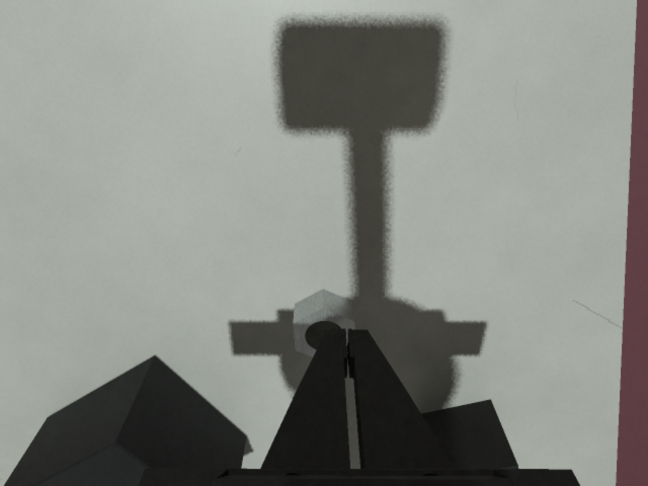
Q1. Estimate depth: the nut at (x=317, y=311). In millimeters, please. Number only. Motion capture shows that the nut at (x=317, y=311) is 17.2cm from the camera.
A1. 172

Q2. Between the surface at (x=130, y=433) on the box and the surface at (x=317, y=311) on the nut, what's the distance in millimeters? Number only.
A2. 82

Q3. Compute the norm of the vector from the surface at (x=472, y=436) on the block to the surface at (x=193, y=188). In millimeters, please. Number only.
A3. 158

